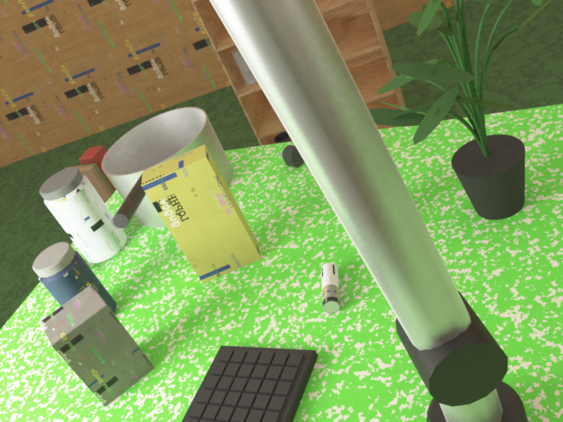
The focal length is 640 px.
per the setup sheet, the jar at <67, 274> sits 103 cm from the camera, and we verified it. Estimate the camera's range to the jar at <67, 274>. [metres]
1.03 m
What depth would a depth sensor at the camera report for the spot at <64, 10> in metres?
3.709 m
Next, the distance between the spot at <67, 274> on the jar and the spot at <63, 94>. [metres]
3.281 m
